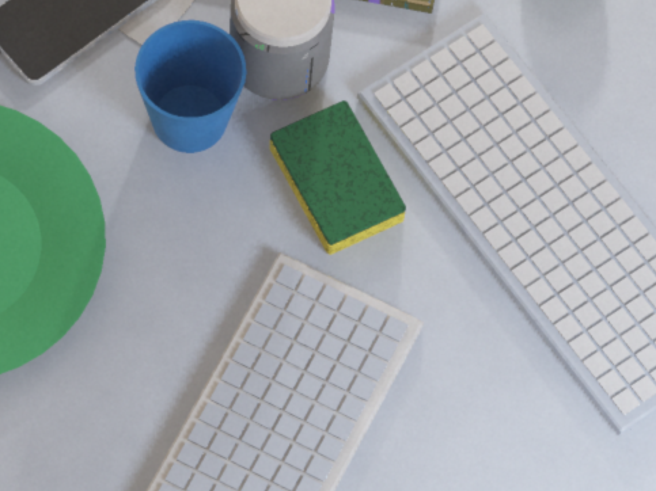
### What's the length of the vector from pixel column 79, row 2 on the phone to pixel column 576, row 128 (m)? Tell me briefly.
My estimate is 0.42 metres.

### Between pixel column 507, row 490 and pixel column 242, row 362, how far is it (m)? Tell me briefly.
Somewhere around 0.23 metres.

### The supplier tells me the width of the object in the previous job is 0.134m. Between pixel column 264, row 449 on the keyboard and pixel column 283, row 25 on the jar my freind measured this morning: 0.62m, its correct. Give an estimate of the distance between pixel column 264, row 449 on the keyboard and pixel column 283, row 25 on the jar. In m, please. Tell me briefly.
No need to estimate: it's 0.62 metres.

